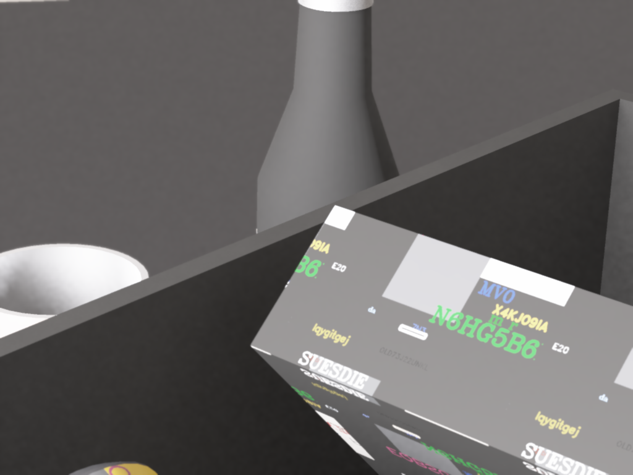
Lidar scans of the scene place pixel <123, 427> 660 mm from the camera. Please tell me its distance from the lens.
660 mm from the camera.
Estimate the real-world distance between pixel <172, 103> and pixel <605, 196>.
4303 mm
